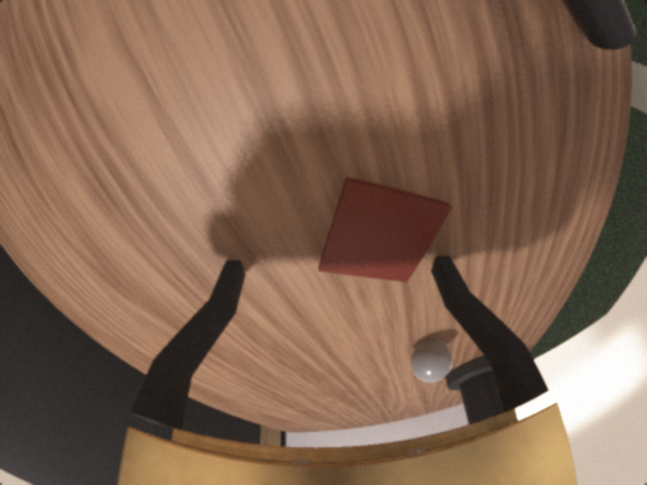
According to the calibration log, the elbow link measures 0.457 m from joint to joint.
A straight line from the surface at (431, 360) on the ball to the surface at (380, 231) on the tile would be 0.136 m long.
